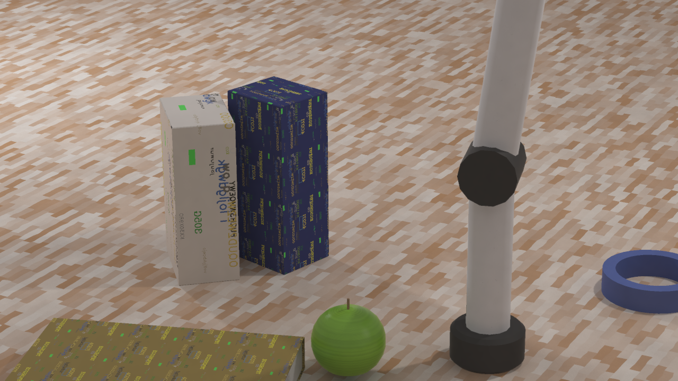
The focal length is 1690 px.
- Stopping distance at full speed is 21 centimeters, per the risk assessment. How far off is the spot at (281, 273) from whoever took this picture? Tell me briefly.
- 174 centimeters, roughly.
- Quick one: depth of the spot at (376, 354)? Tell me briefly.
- Depth: 151 centimeters.
